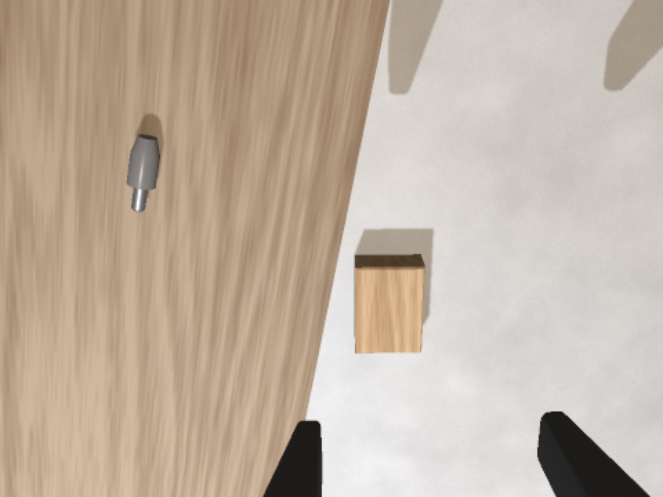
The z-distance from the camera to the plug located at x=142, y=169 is 0.23 m.
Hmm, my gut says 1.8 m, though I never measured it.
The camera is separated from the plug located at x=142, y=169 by 0.23 m.
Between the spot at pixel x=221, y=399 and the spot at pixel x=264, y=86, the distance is 0.149 m.
